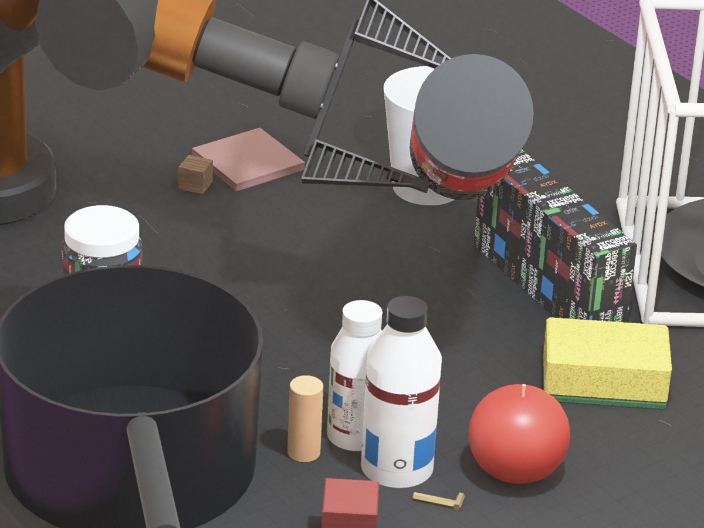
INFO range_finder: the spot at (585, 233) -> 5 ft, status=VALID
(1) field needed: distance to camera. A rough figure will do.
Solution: 5 ft
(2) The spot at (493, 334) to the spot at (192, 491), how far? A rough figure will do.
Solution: About 1 ft
